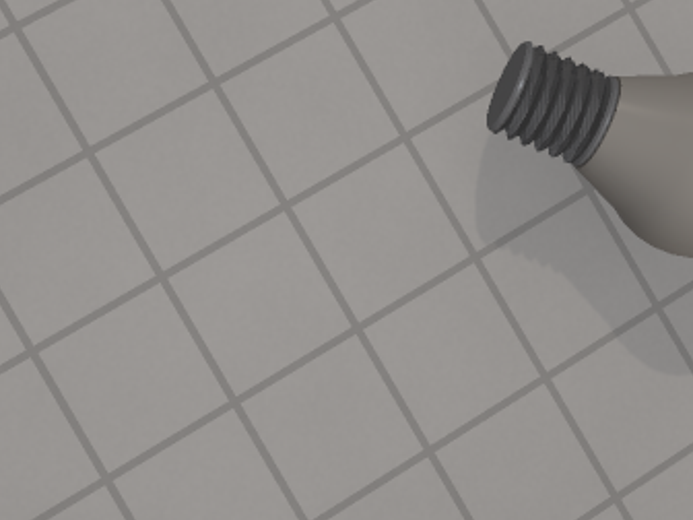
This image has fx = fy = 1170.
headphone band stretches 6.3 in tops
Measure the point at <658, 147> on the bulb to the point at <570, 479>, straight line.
about 1.7 in
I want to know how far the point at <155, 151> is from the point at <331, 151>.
about 0.9 in
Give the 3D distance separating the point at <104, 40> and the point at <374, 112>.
about 1.4 in
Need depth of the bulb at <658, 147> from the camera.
about 5.3 in
